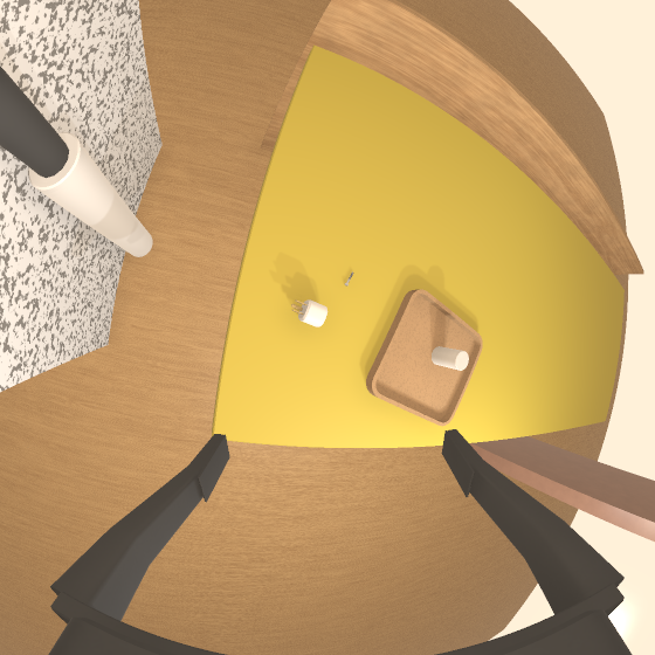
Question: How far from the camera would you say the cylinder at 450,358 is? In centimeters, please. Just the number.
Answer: 45.9

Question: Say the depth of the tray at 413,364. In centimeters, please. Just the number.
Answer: 49

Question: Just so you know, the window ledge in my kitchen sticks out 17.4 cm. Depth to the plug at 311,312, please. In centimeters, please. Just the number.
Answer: 38.7

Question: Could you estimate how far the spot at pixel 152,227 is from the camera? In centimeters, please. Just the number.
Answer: 83.8

